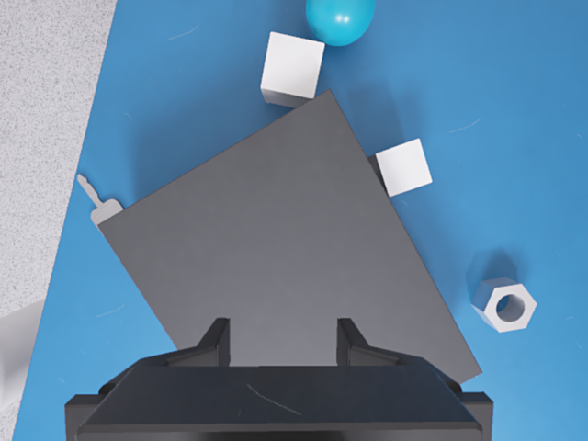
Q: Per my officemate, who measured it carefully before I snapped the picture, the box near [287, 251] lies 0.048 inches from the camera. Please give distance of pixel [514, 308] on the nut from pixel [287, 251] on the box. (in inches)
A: 8 inches.
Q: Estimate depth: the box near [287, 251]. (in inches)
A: I think there's been a mix-up: it looks like 9 inches, not 0.048 inches.
